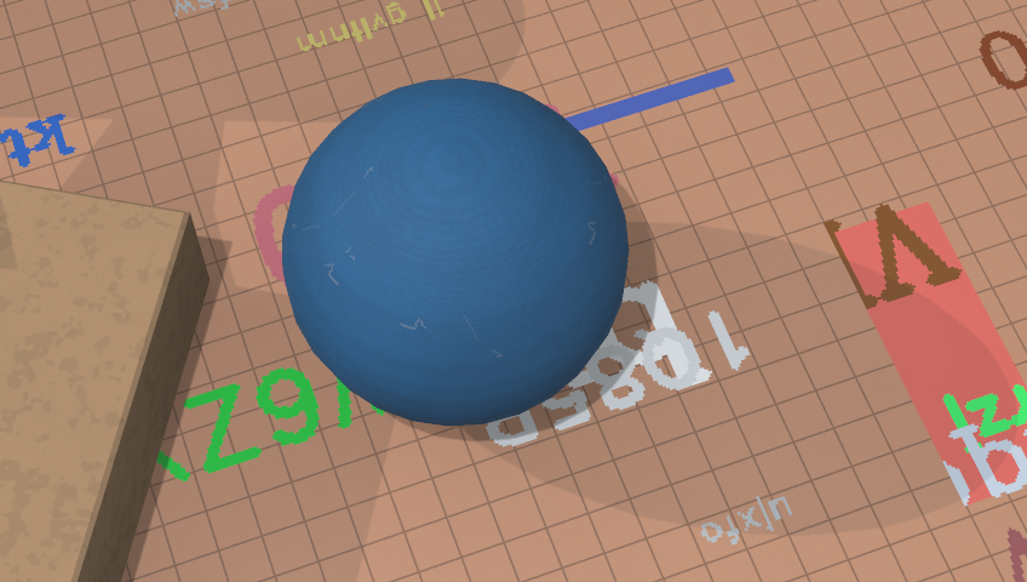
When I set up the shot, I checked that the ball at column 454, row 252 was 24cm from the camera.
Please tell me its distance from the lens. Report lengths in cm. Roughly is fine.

24

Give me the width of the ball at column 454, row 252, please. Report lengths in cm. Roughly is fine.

4

